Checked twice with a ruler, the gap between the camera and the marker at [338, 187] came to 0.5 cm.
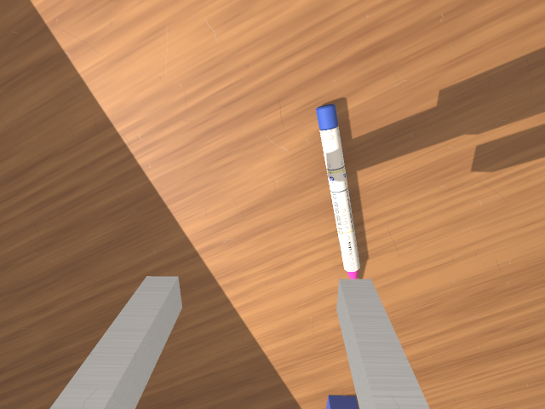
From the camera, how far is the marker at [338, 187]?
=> I think there's been a mix-up: it looks like 20.5 cm, not 0.5 cm.
